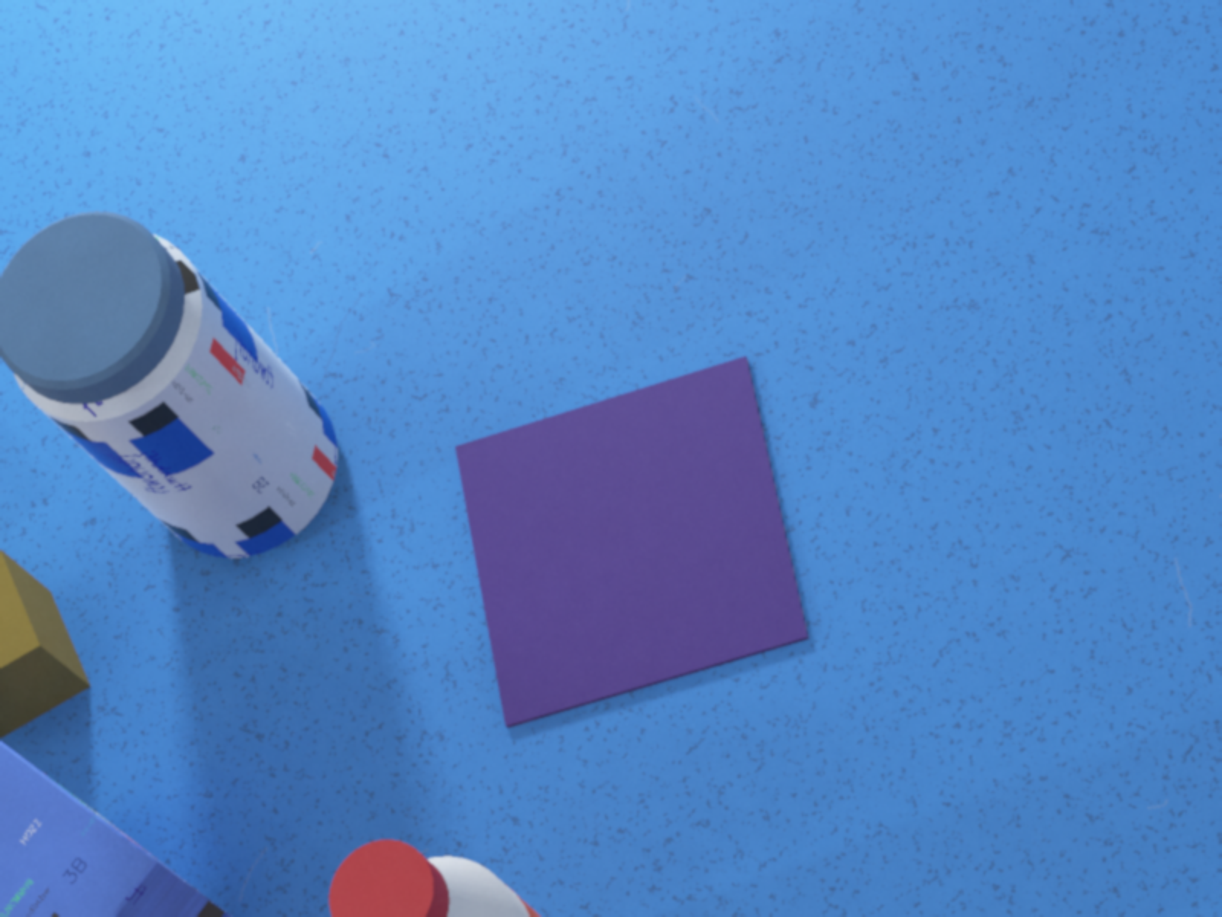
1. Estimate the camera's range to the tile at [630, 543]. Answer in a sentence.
Measured from the camera, the tile at [630, 543] is 1.27 metres away.
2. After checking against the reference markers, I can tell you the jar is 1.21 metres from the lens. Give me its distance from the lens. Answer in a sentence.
In camera coordinates, the jar has a depth of 1.21 metres.
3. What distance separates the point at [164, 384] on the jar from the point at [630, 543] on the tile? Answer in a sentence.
The point at [164, 384] on the jar and the point at [630, 543] on the tile are 0.16 metres apart.
